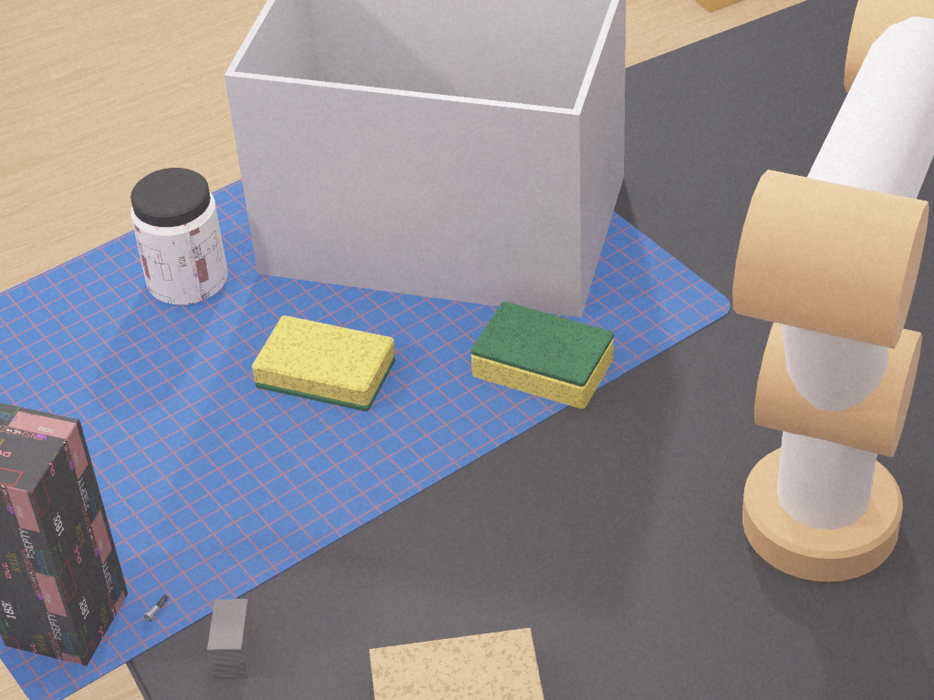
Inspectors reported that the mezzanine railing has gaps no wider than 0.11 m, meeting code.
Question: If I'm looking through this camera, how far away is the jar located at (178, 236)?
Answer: 1.6 m

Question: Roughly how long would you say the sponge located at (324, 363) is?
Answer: 0.11 m

